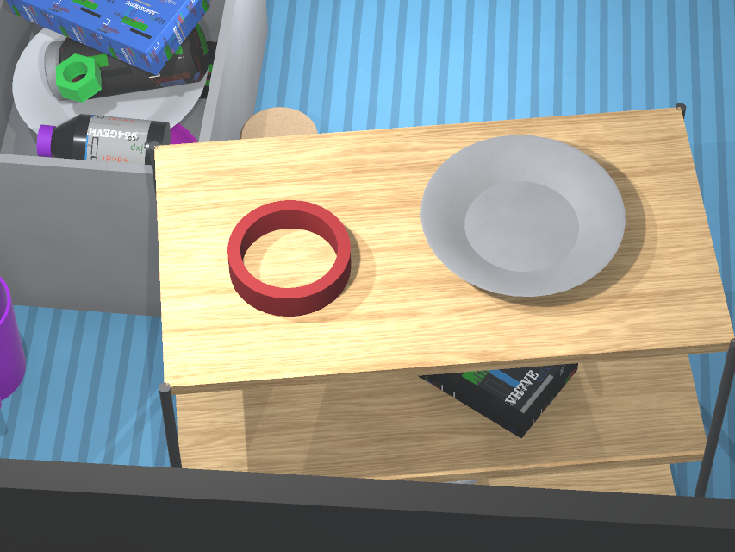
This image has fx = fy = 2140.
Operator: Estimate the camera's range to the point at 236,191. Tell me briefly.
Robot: About 5.7 ft from the camera.
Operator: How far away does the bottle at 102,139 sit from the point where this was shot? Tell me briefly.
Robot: Approximately 6.5 ft.
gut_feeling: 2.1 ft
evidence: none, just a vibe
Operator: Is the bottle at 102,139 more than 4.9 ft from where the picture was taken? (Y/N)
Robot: Y
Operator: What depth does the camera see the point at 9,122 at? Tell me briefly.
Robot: About 7.2 ft.
